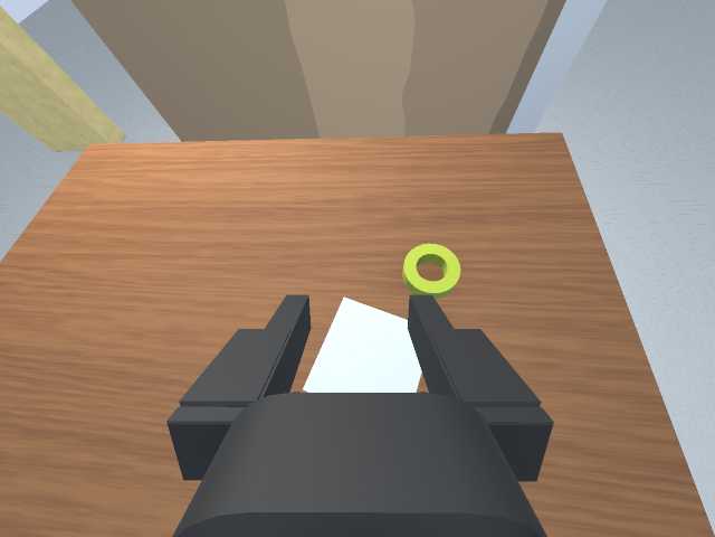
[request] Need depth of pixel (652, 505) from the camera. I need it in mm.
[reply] Roughly 195 mm.
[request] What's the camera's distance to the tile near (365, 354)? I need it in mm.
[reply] Looks like 257 mm.
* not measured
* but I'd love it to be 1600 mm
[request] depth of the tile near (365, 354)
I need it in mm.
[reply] About 257 mm.
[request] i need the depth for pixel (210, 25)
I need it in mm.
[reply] About 449 mm.
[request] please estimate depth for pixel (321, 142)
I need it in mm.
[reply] It's about 405 mm away.
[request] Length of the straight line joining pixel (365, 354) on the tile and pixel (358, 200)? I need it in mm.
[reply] It comes to 194 mm.
